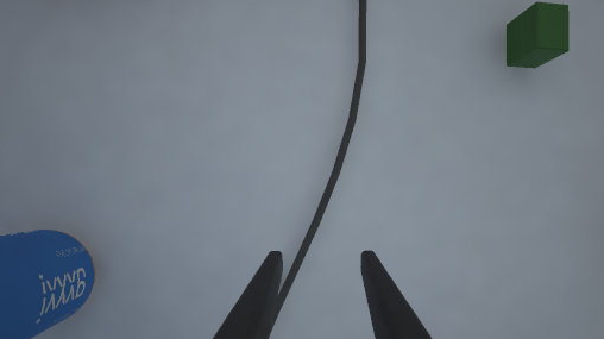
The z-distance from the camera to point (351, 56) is 7.8 in.
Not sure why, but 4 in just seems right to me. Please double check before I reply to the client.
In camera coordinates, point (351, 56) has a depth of 7.8 in.
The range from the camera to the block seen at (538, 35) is 7 in.
